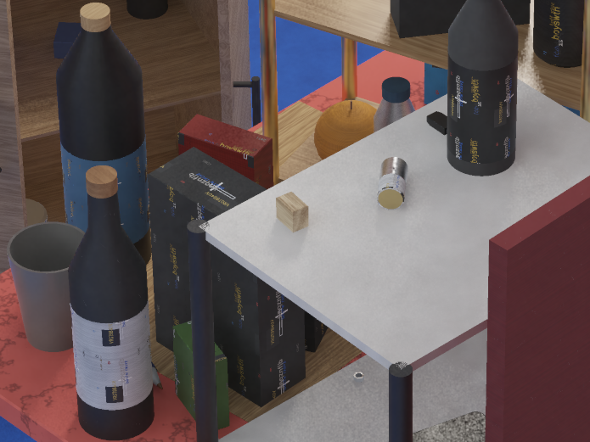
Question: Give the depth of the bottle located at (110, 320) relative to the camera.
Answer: I'd estimate 3.41 meters.

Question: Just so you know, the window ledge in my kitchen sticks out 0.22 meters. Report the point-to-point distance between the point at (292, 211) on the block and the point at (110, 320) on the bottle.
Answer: It comes to 0.24 meters.

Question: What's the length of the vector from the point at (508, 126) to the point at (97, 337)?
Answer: 0.45 meters

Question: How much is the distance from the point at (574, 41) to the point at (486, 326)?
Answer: That's roughly 0.48 meters.

